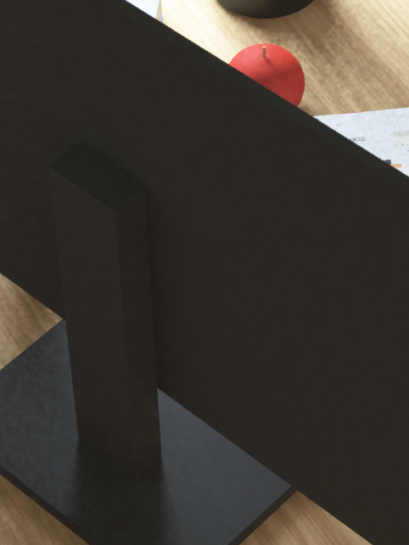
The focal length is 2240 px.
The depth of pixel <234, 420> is 141.5 centimeters.
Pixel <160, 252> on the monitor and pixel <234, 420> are 13.1 centimeters apart.
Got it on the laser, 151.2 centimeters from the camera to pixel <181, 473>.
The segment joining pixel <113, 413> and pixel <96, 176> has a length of 21.2 centimeters.
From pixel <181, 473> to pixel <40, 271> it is 16.7 centimeters.
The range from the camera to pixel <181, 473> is 151.2 centimeters.
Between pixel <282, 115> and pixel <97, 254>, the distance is 22.4 centimeters.
